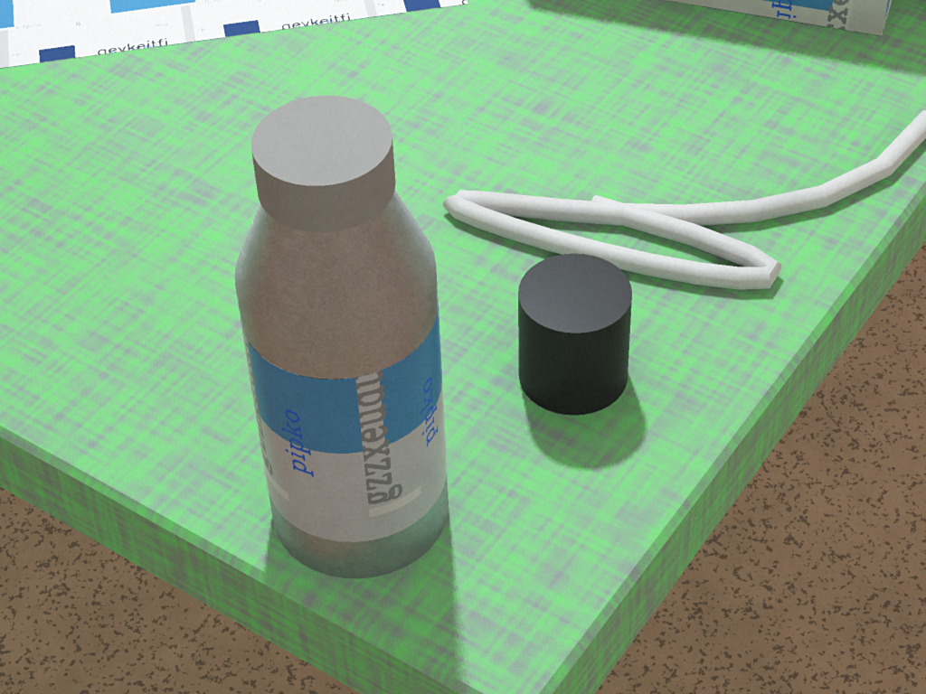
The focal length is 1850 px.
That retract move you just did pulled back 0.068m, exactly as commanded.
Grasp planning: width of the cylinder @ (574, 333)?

Around 0.029m across.

